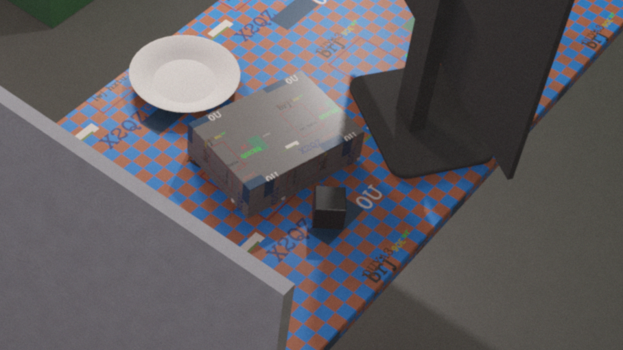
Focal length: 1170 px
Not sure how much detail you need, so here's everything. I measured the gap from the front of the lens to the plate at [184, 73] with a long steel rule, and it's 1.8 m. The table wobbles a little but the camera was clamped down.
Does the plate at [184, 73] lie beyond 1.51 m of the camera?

yes

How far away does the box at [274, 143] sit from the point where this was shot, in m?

1.64

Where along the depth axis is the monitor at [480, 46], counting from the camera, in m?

1.53

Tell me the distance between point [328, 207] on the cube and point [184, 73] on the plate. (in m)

0.36

